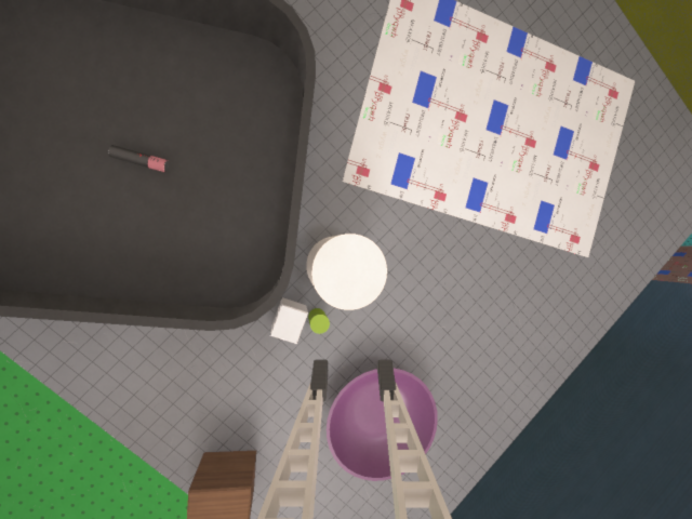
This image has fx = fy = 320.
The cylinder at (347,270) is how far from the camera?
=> 9.6 inches.
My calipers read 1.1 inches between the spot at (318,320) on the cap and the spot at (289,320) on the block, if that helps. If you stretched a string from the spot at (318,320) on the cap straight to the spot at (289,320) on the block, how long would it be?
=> 1.1 inches.
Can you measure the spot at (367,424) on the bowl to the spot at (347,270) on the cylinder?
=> 7.5 inches.
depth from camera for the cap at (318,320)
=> 11.9 inches.
